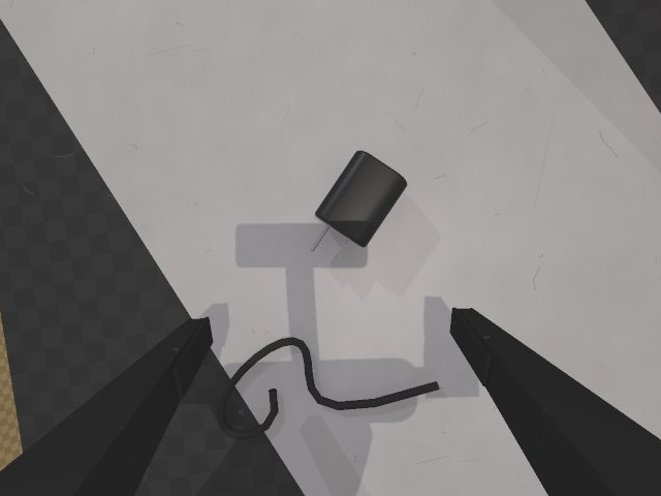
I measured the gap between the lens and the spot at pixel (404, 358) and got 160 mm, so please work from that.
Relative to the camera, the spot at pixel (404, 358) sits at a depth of 160 mm.
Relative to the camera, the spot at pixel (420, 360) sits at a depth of 160 mm.
